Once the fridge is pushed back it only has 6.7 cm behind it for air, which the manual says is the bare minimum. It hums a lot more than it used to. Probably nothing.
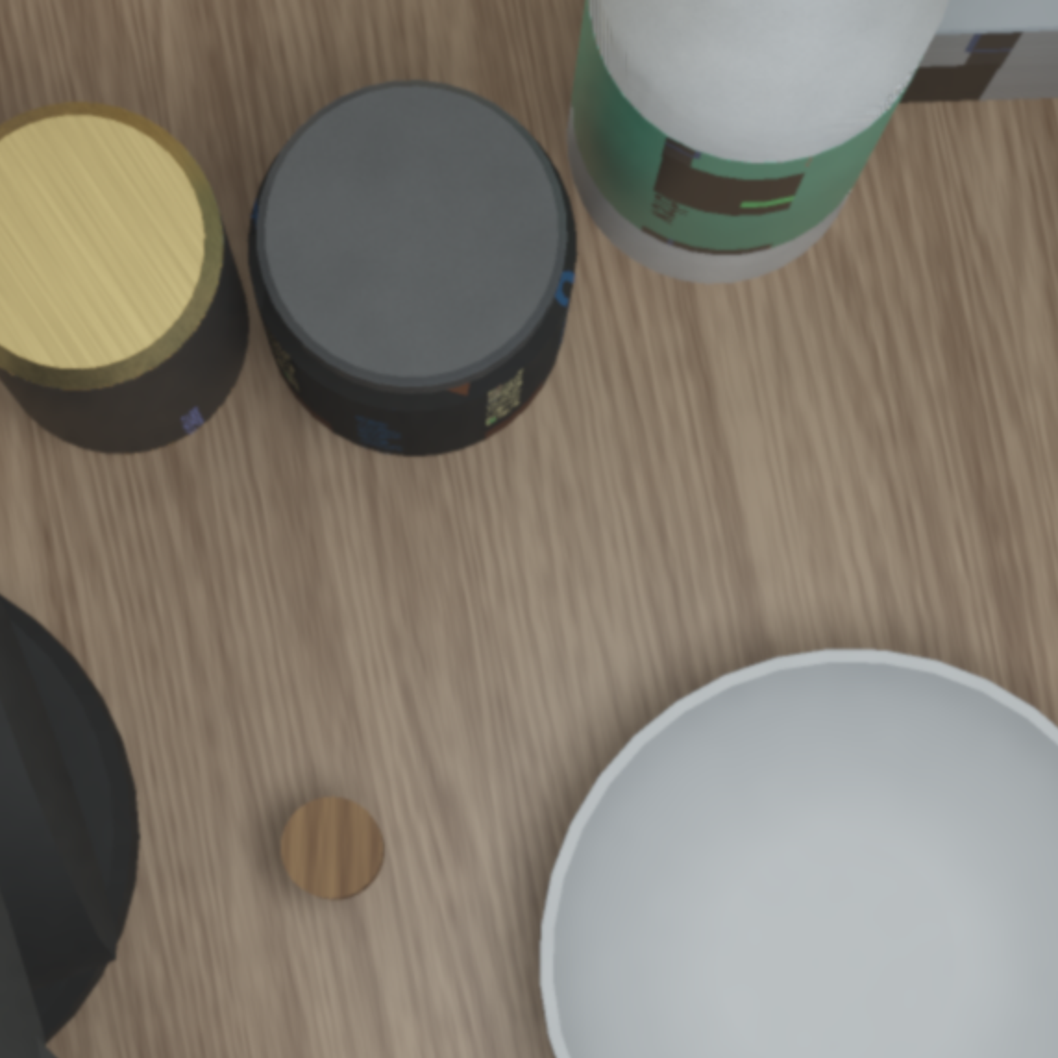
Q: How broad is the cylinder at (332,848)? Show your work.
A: Distance ~ 93.0 cm
Edge pixels: (282, 848), (383, 848)
Size in pixels = 383 - 282 = 101 px
Focal length ~ 3740 px
Actual size = distance * size in pixels / focal length = 93.0 * 101 / 3740 = 2.5 cm
